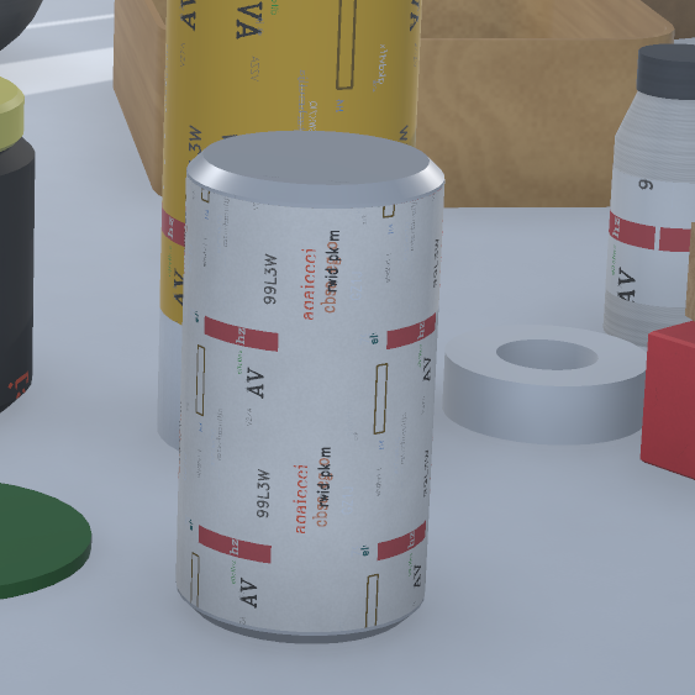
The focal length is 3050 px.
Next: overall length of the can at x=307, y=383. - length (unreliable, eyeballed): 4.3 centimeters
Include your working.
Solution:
Distance ≈ 78.9 cm
Edges: (303, 643), (316, 131)
Size in the image = √((316 − 303)² + (643 − 131)²) = 512 px
Real size = distance × size in the image ÷ focal length = 78.9 × 512 ÷ 3050 = 13.2 cm
